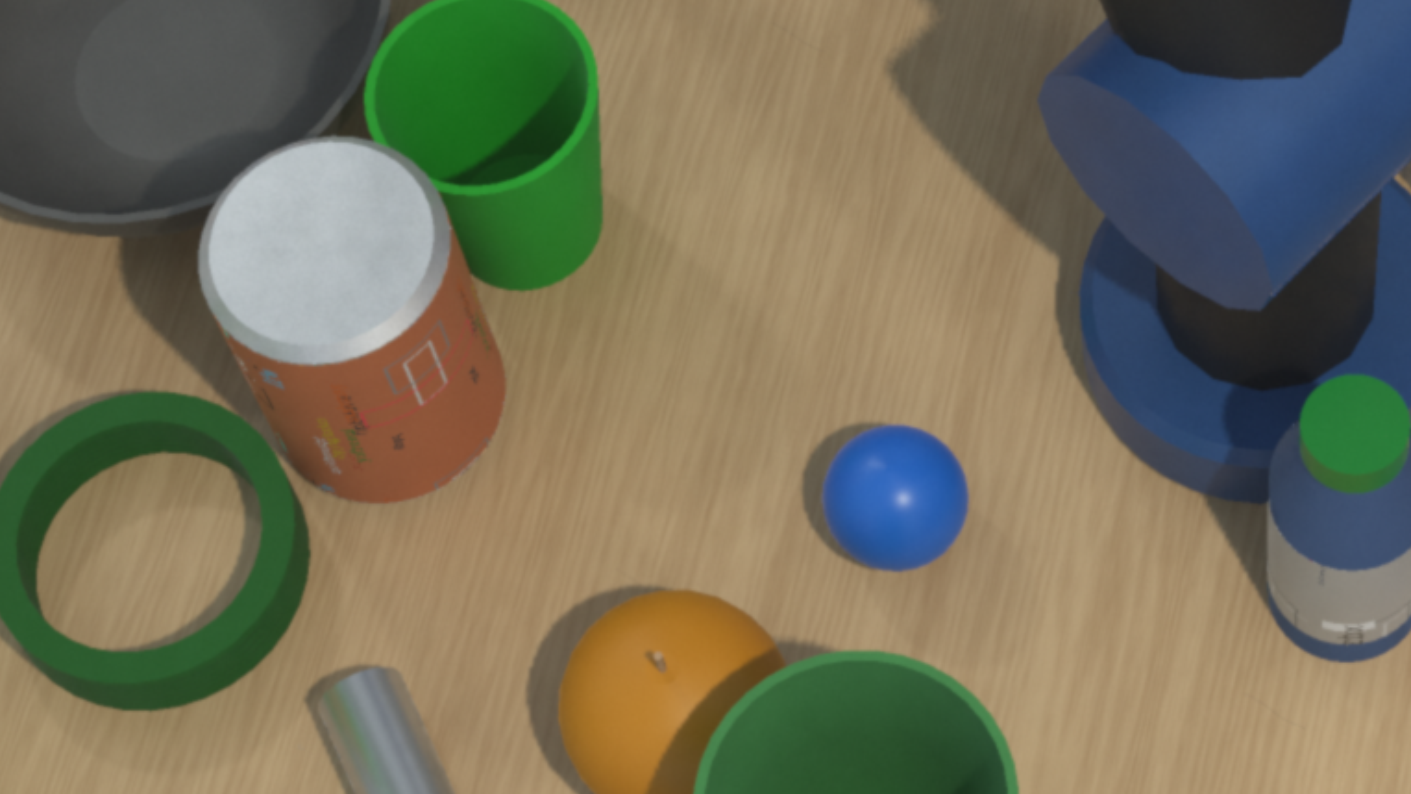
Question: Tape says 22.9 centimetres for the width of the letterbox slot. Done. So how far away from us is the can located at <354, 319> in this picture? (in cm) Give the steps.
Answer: True size ~ 7.1 cm
Edge pixels: (241, 366), (469, 275)
Size in the image = sqrt((469 - 241)**2 + (366 - 275)**2) = 245 px
Focal length ~ 4120 px
Distance = focal length * true size / size in the image = 4120 * 7.1 / 245 = 119.4 cm
